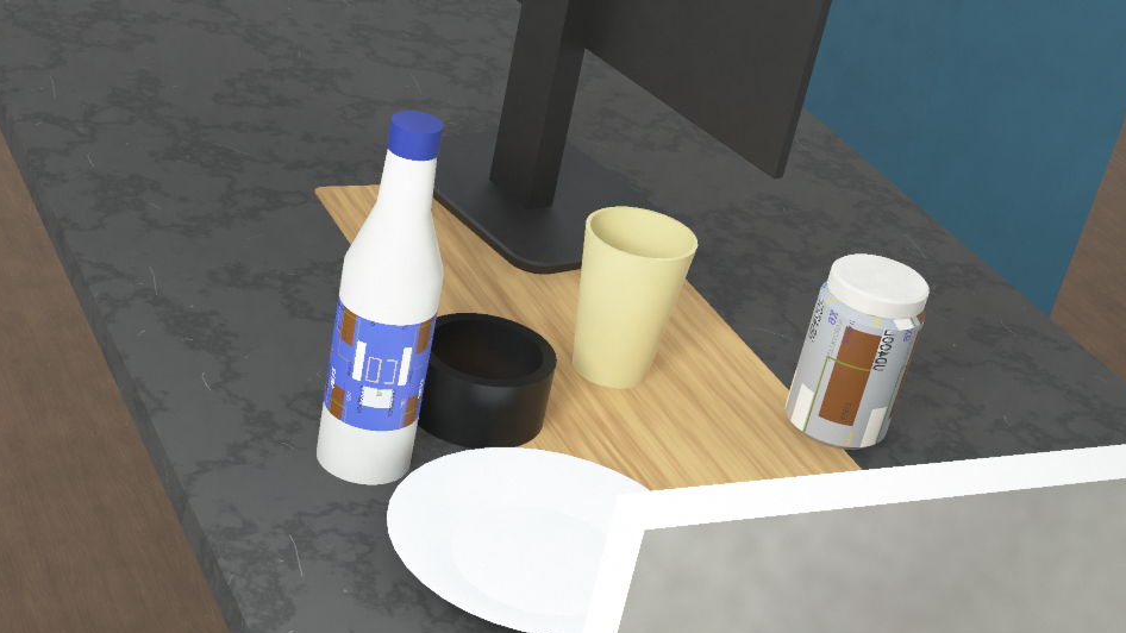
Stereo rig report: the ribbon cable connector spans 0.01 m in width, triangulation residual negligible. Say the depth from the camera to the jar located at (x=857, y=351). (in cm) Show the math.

Actual size ≈ 7.0 cm
Opposite edges: (807, 335), (907, 369)
Apparent size = √((907 − 807)² + (369 − 335)²) = 106 px
Focal length ≈ 1960 px
Depth = focal length × actual size / apparent size = 1960 × 7.0 / 106 = 129.4 cm
